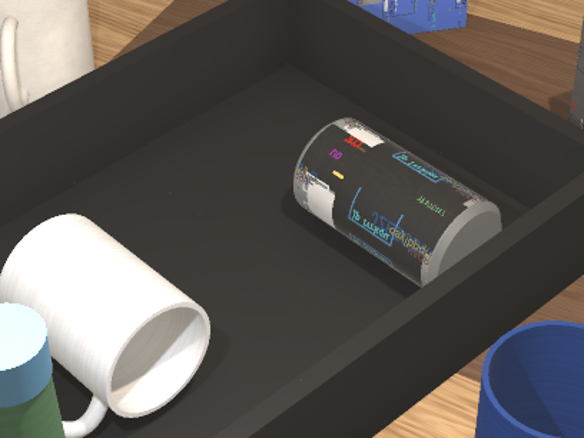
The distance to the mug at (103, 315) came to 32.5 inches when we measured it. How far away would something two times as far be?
65 inches.
